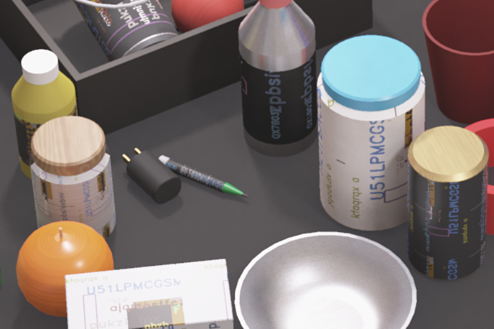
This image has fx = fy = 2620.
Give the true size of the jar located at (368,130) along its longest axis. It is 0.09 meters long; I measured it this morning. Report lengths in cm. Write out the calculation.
True span ≈ 9.0 cm, as given
No estimate is needed, so the answer is 9.0 cm.
